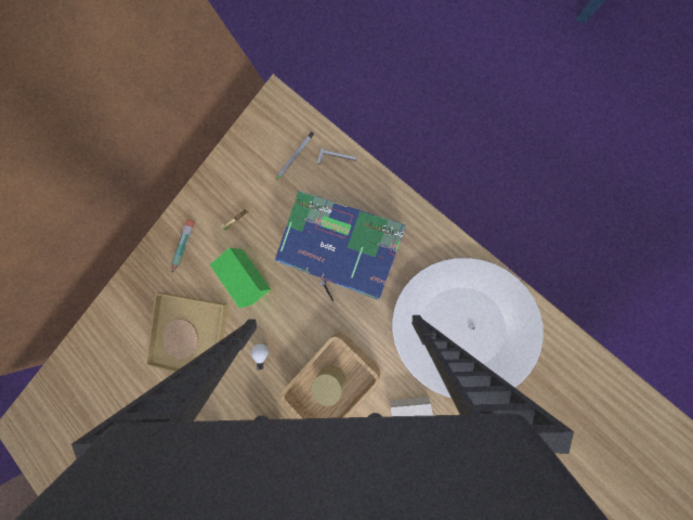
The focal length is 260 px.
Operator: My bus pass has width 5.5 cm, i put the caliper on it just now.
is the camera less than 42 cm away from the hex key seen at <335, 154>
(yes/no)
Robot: no
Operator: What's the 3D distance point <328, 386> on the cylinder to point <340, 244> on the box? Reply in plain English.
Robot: The distance is about 24.8 cm.
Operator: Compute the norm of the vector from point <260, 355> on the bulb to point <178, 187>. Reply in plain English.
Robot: It comes to 56.8 cm.
